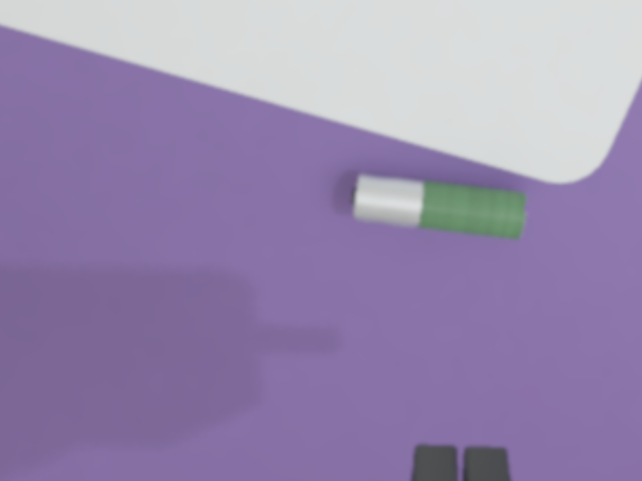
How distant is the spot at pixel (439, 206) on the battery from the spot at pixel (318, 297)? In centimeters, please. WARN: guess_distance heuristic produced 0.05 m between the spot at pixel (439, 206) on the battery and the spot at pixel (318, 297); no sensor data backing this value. about 5.7 cm
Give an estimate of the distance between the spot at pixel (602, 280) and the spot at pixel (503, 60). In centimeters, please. about 8 cm
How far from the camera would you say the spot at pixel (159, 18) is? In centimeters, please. about 24.8 cm
